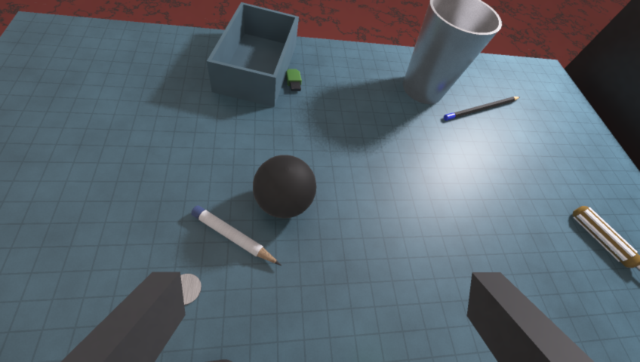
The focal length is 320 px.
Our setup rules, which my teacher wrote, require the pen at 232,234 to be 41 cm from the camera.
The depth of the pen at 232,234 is 27.2 cm.
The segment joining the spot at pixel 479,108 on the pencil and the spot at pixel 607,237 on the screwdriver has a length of 20 cm.
